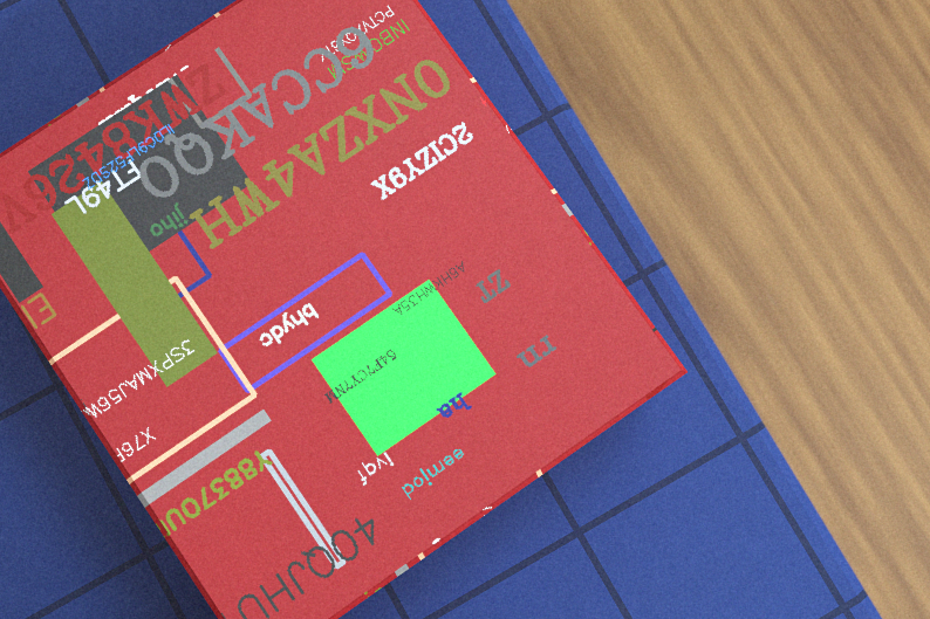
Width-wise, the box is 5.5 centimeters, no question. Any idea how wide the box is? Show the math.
Actual span: about 5.5 cm (given)
No estimate is needed, so the answer is 5.5 cm.
